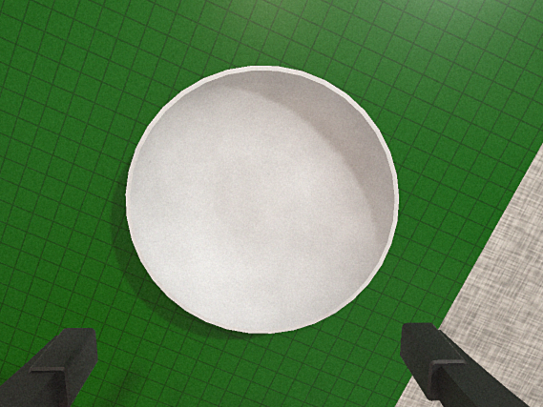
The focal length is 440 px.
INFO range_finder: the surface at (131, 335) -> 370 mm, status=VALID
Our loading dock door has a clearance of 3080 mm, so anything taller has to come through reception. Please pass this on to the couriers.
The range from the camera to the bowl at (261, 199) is 346 mm.
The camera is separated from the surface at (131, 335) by 370 mm.
